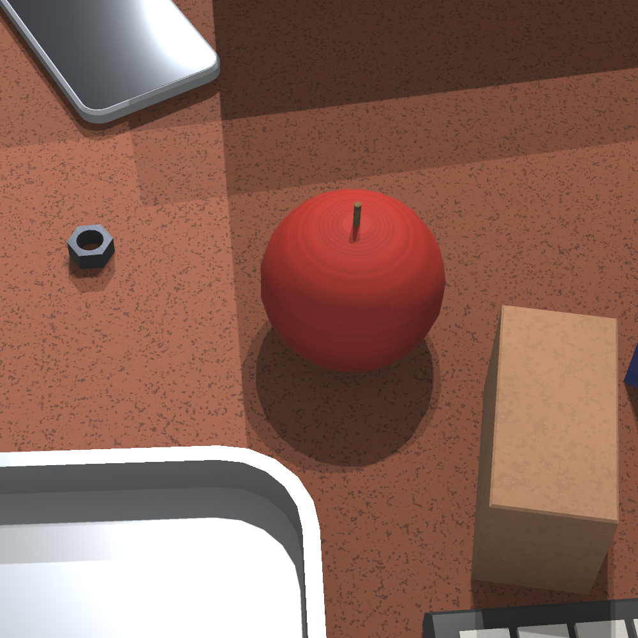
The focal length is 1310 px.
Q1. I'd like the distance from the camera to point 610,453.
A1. It's about 423 mm away.

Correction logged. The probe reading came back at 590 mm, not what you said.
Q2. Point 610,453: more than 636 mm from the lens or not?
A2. no

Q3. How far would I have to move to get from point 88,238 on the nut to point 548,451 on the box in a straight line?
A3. It comes to 301 mm.

